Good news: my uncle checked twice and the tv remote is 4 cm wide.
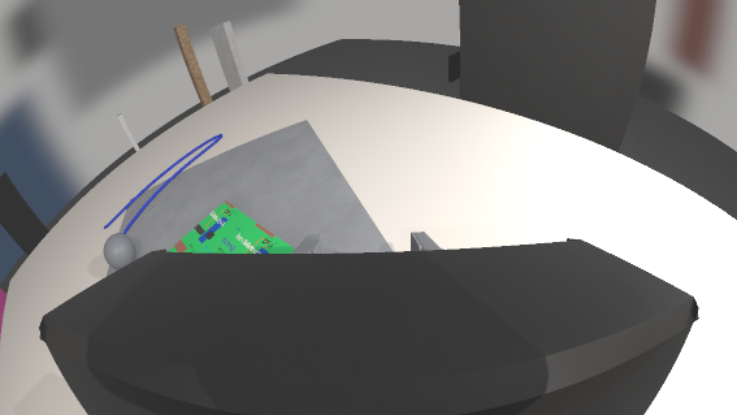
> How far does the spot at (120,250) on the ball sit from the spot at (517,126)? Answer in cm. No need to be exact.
51 cm
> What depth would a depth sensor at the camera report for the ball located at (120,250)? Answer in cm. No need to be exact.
23 cm
